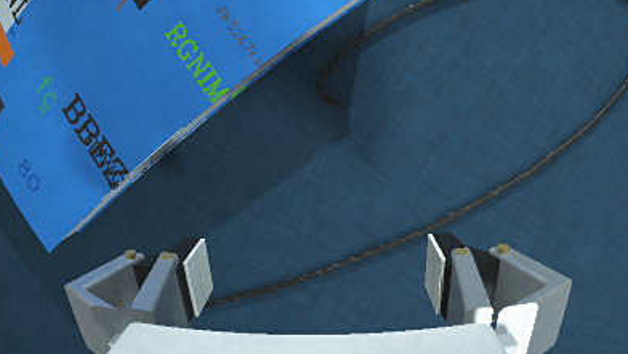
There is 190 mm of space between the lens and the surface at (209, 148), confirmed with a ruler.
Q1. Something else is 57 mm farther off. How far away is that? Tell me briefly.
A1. It works out to 247 mm.

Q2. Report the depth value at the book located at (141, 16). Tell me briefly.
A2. Depth: 144 mm.

